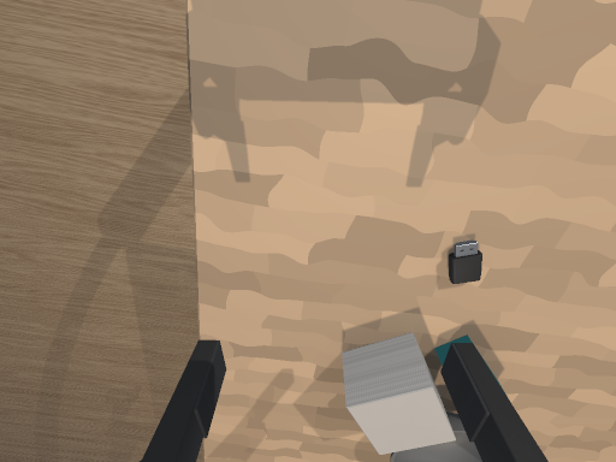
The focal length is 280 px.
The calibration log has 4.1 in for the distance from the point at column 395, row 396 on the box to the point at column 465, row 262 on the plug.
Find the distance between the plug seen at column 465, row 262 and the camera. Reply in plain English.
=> The camera is 7.5 in from the plug seen at column 465, row 262.
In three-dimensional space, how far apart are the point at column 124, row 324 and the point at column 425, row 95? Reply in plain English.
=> 63 in
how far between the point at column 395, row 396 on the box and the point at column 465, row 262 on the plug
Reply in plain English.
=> No need to estimate: it's 4.1 in.
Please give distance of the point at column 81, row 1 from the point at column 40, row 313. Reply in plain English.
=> I get 52 in.
